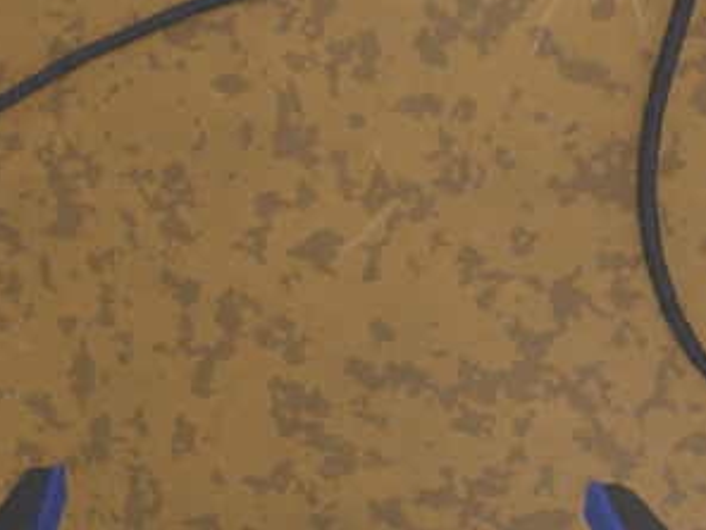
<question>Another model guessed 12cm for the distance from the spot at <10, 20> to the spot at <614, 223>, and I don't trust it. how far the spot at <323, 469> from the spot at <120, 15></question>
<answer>18cm.</answer>
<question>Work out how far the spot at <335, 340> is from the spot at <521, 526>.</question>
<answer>9cm.</answer>
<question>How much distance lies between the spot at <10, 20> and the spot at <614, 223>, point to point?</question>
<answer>22cm.</answer>
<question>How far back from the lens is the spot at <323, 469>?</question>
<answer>30cm.</answer>
